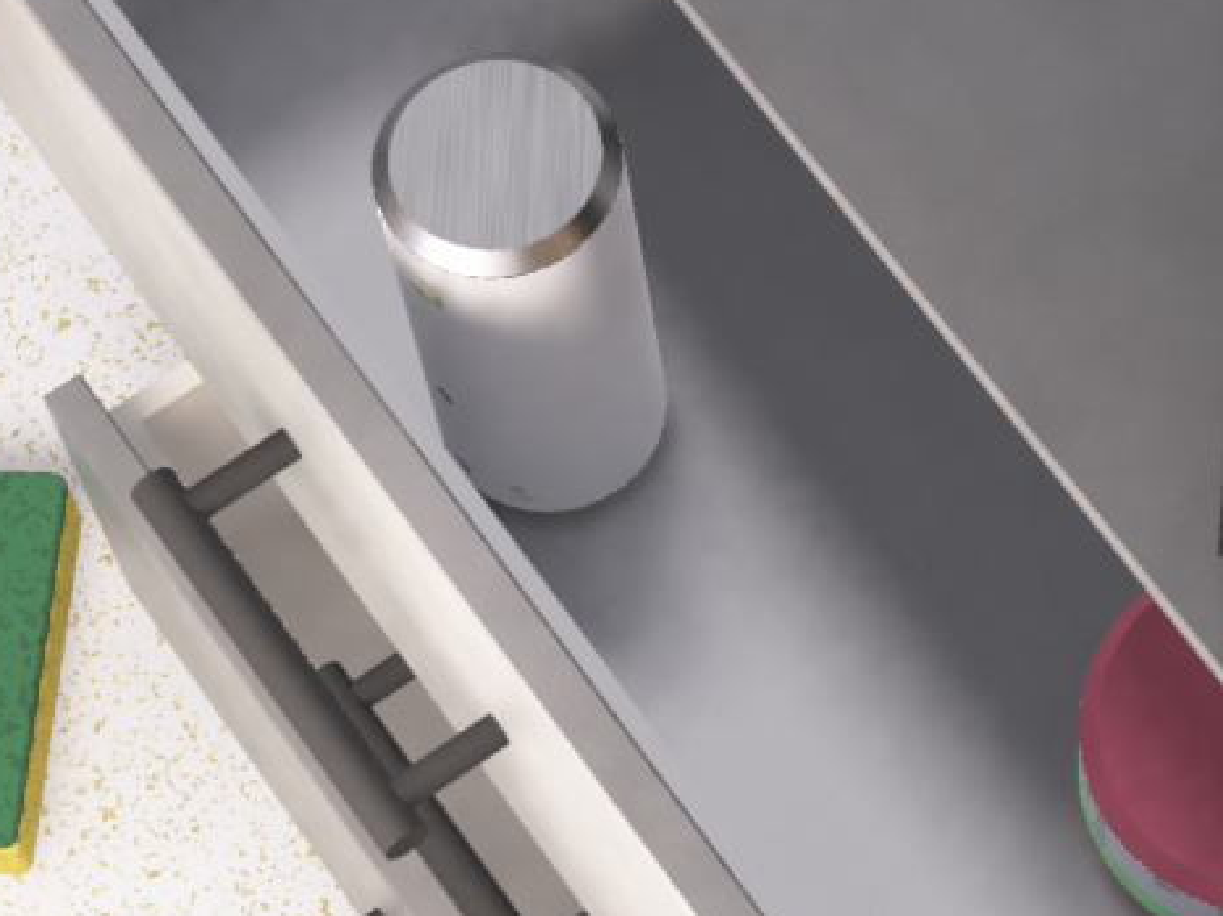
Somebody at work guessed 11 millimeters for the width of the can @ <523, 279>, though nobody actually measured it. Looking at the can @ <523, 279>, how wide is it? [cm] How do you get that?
Distance from the camera ≈ 106.9 cm
Edge pixels: (409, 311), (638, 254)
Span in the image = sqrt((638 - 409)^2 + (311 - 254)^2) = 236 px
Focal length ≈ 5020 px
Real span = distance from the camera * span in the image / focal length = 106.9 * 236 / 5020 = 5.0 cm
